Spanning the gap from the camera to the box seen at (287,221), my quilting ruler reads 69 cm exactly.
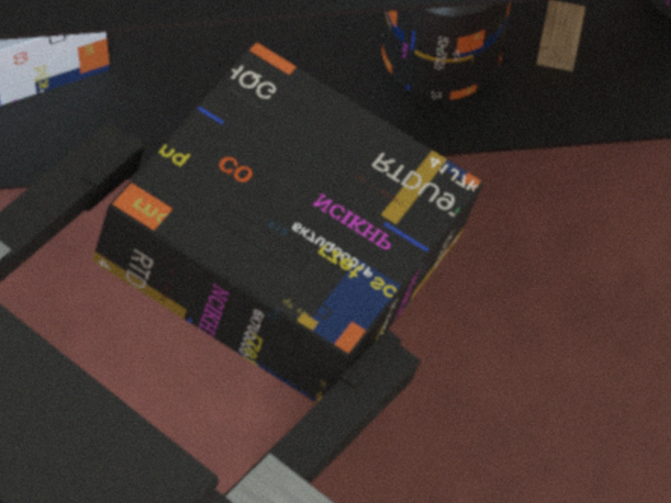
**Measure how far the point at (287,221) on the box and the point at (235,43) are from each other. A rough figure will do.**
76 cm

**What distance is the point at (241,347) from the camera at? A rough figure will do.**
69 cm

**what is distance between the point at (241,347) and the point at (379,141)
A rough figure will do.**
6 cm

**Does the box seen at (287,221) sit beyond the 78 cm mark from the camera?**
no

